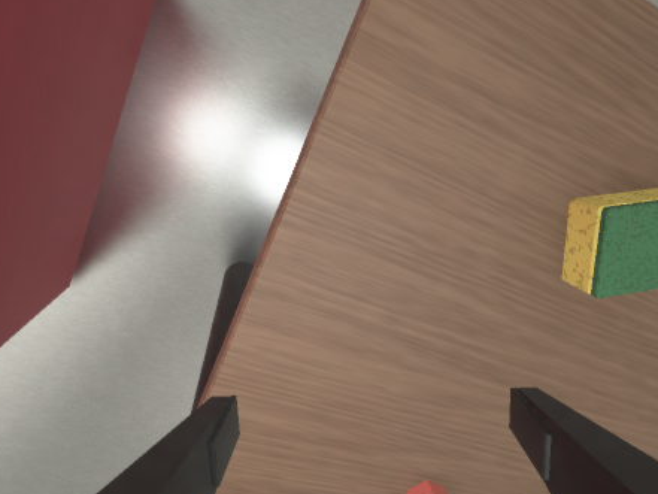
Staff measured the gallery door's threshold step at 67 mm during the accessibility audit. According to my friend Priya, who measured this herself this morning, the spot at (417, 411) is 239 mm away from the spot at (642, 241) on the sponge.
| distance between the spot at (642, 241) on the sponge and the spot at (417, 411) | 239 mm |
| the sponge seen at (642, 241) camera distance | 311 mm |
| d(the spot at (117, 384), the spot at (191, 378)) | 216 mm |
